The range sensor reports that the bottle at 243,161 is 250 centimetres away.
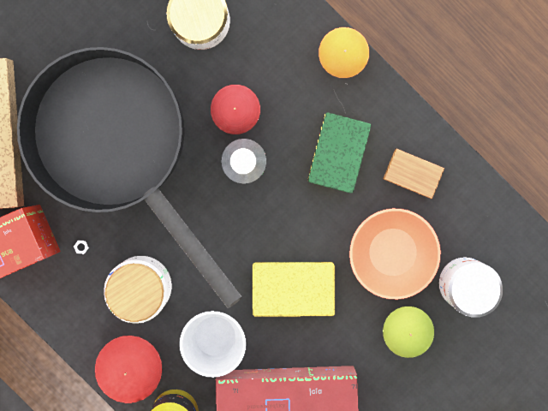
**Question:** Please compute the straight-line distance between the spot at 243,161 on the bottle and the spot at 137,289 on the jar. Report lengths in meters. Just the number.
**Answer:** 0.27

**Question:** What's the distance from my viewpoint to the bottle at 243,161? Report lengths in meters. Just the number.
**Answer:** 2.5

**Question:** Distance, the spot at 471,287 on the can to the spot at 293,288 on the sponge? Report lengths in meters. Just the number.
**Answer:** 0.3

